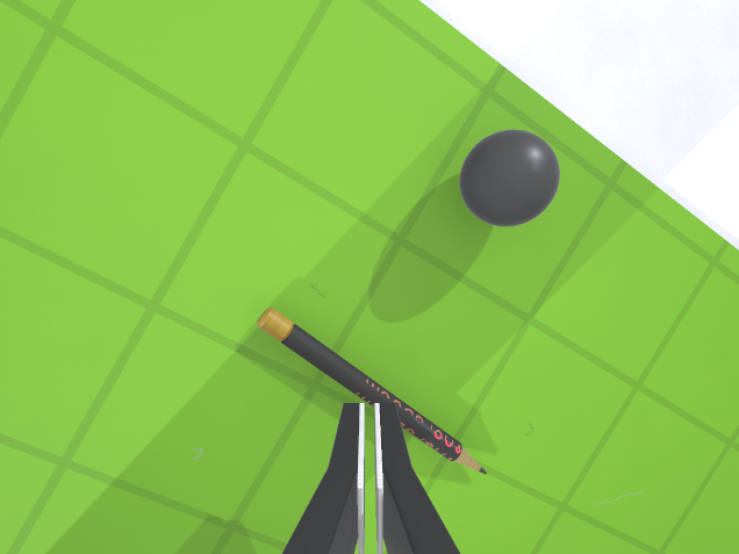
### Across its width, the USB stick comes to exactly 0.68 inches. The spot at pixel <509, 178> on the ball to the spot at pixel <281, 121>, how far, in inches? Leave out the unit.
2.8

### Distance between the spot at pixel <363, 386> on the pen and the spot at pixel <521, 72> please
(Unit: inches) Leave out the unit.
4.7

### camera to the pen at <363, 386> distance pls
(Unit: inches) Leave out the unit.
5.2

